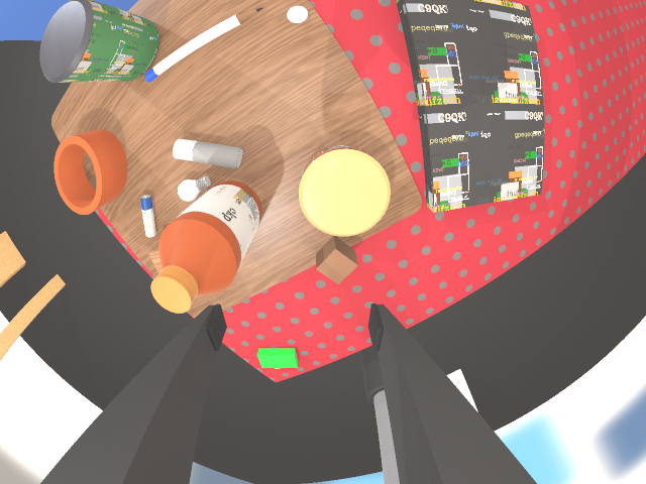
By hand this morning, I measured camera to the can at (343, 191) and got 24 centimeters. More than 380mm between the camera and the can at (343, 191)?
no
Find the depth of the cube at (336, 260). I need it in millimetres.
approx. 279mm
